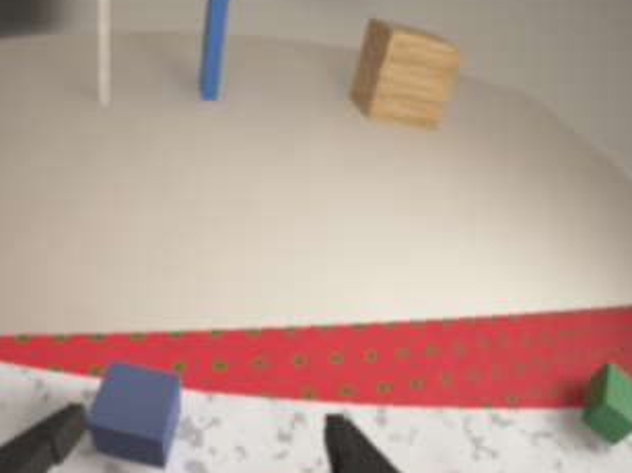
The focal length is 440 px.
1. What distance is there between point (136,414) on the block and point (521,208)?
~259.1 centimeters
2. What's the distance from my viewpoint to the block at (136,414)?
~13.3 centimeters
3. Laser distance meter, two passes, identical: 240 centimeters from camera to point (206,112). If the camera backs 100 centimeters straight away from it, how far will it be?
340 centimeters
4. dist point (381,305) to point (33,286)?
~115.3 centimeters
